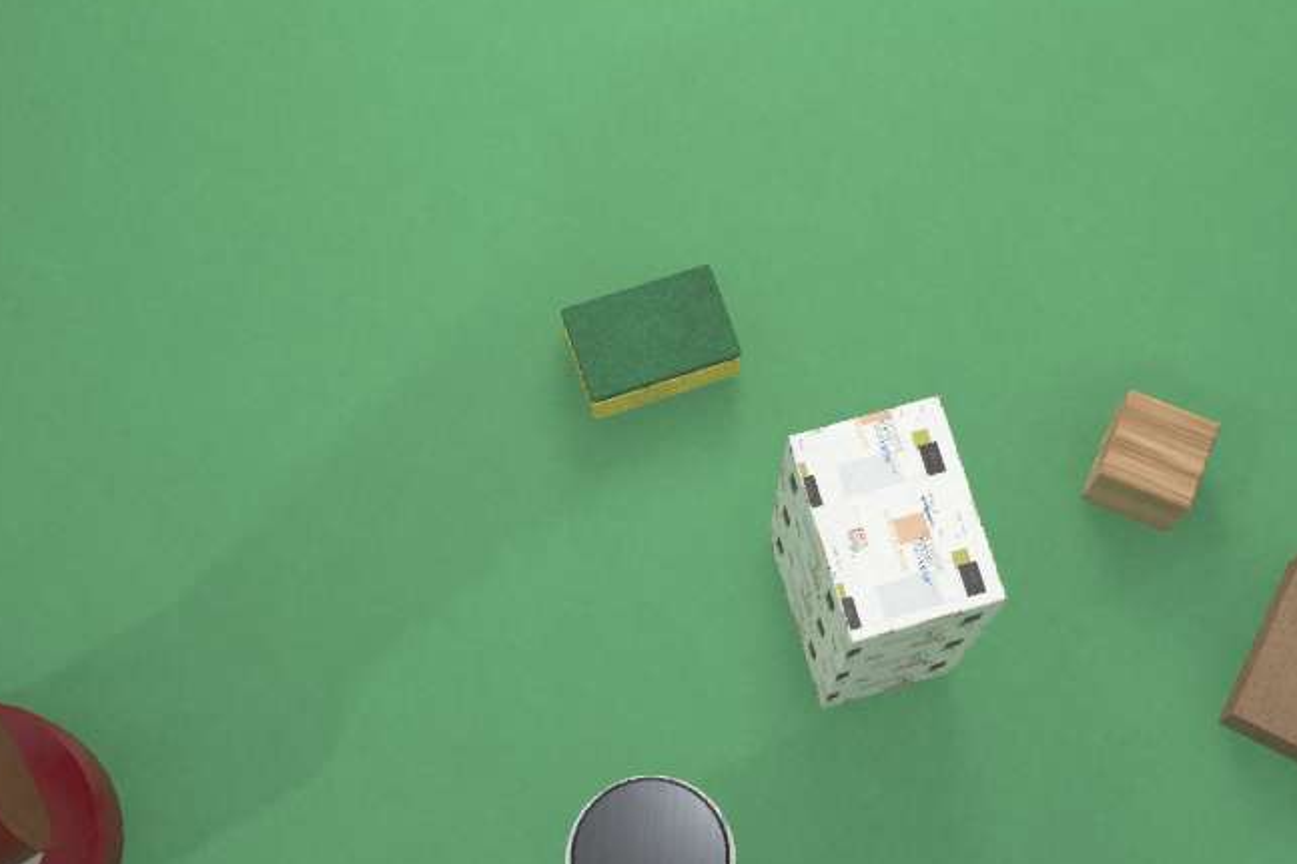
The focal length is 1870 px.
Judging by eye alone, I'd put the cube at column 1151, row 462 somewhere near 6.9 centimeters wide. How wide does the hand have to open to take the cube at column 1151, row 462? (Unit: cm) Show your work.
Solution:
Distance from the camera ≈ 98.2 cm
Opposite edges: (1103, 443), (1198, 480)
Span in the image = sqrt((1198 - 1103)^2 + (480 - 443)^2) = 102 px
Physical span = distance from the camera * span in the image / focal length = 98.2 * 102 / 1870 = 5.4 cm
